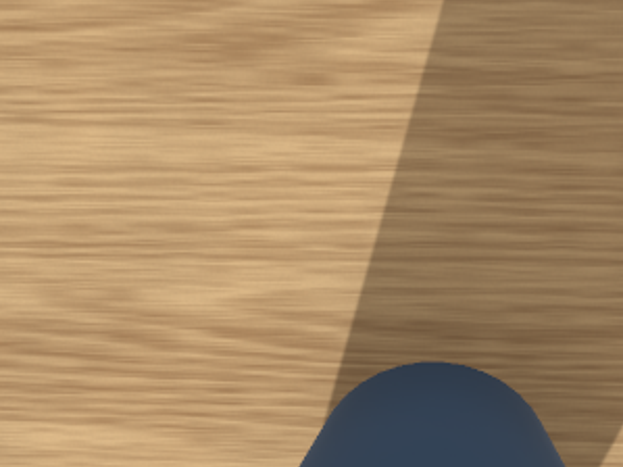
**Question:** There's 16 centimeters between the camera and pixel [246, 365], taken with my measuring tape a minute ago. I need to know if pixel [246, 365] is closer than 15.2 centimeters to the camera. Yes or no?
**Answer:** no

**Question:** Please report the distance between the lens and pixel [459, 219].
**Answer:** about 14.7 centimeters

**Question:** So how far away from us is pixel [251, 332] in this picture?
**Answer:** about 15.8 centimeters

